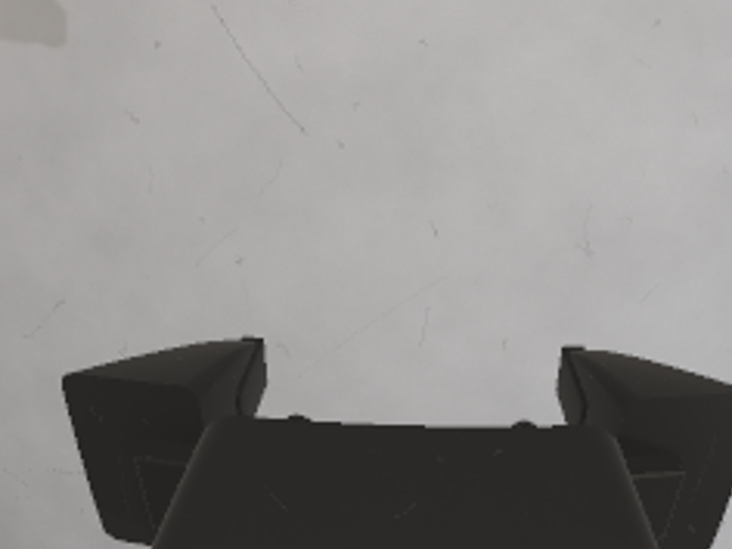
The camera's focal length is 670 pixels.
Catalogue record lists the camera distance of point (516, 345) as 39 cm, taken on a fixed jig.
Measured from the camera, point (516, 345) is 39 cm away.
